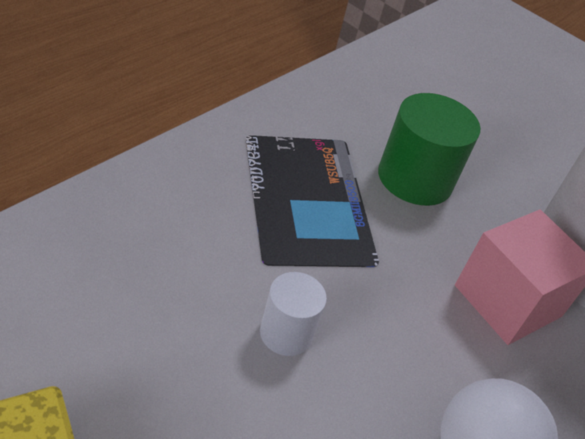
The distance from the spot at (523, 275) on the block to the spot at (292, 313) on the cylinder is 3.8 inches.
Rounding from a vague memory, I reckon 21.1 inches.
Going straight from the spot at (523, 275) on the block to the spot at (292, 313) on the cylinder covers 3.8 inches.
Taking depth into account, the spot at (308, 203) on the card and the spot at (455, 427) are 5.3 inches apart.
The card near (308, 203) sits 13.6 inches from the camera.
